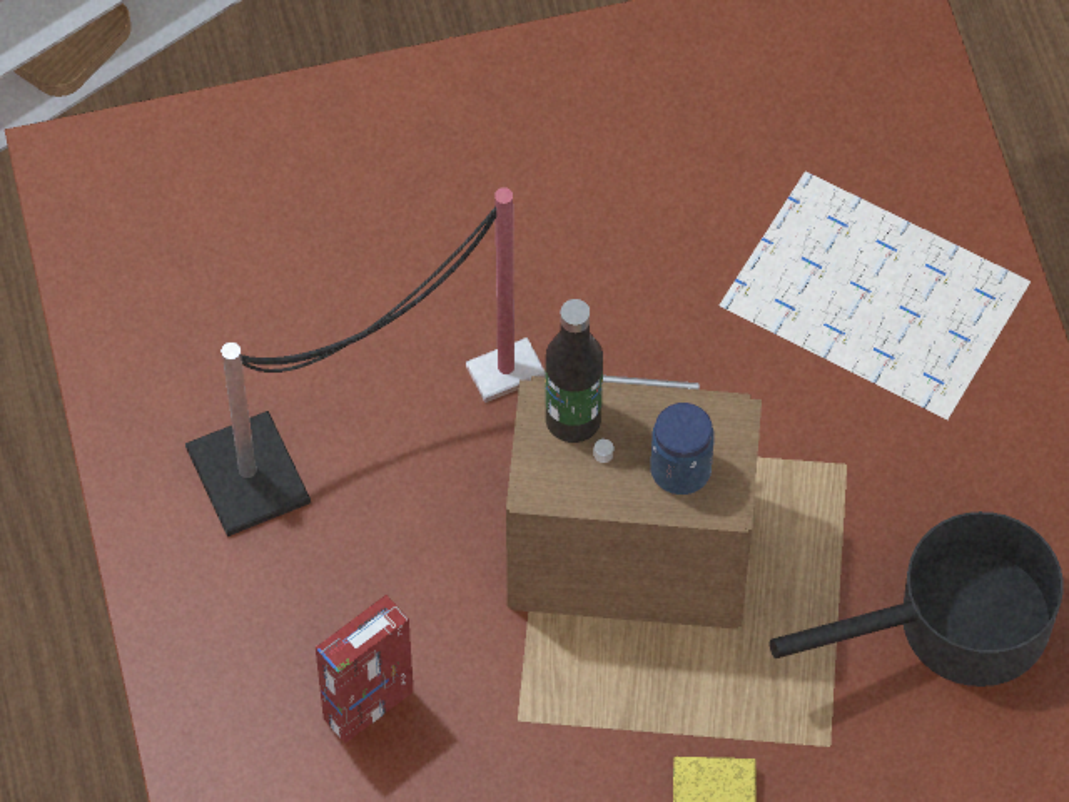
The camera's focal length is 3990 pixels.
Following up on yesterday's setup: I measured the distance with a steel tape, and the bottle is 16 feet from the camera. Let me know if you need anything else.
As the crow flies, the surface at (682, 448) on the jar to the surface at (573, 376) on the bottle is 0.5 feet.
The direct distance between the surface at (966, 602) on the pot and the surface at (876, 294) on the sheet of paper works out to 1.6 feet.
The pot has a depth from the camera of 17.2 feet.
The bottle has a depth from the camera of 16 feet.
